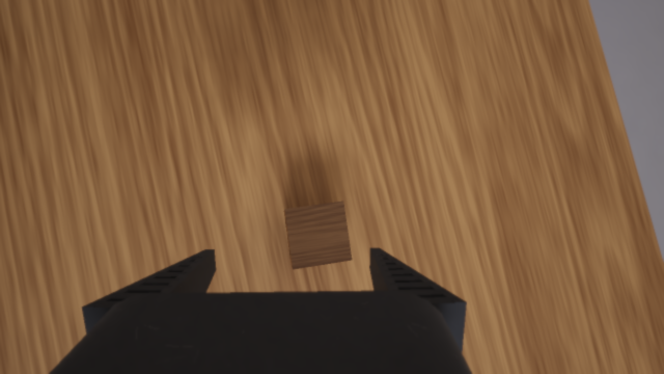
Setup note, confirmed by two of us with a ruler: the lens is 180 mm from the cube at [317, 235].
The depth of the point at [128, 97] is 201 mm.
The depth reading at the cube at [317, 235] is 180 mm.
